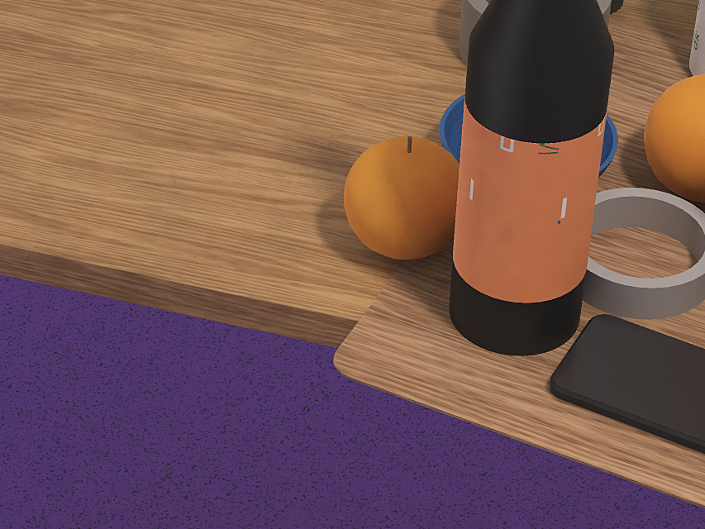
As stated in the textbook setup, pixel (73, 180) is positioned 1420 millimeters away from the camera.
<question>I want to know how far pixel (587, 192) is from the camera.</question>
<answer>1233 millimeters</answer>
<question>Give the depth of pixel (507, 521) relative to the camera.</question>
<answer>2460 millimeters</answer>
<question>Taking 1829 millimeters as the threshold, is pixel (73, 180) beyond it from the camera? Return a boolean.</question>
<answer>false</answer>
